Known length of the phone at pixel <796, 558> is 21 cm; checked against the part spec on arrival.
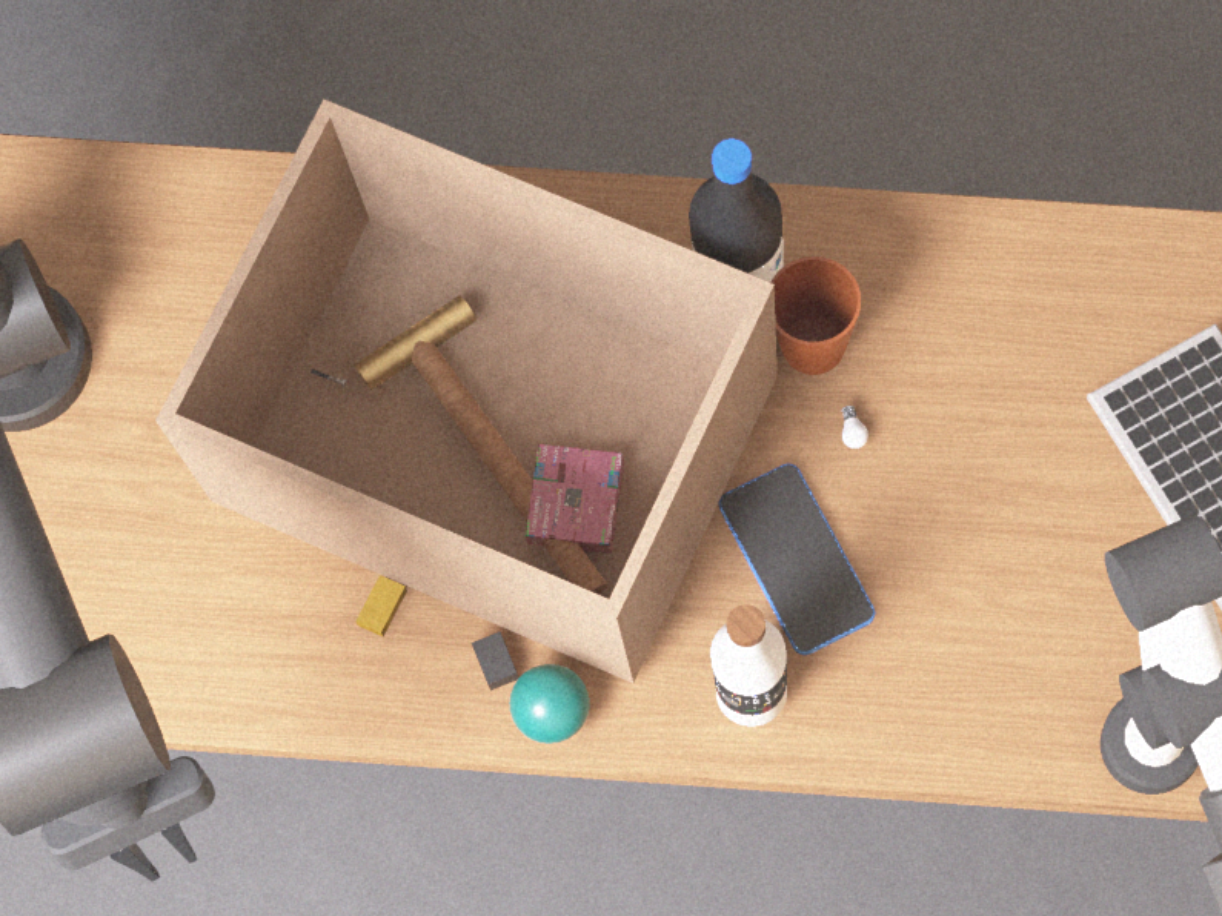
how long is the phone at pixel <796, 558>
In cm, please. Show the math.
Real span = 21.0 cm, as given
Answer: 21.0 cm
